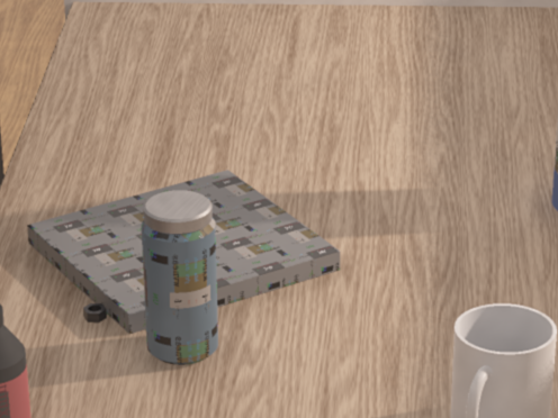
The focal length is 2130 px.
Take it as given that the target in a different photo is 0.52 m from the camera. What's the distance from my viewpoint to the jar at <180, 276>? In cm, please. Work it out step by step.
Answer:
True span ≈ 15.6 cm
Edge pixels: (177, 190), (181, 364)
Span in the image = √((181 − 177)² + (364 − 190)²) = 174 px
Distance = focal length × true span ÷ span in the image = 2130 × 15.6 ÷ 174 = 191.0 cm
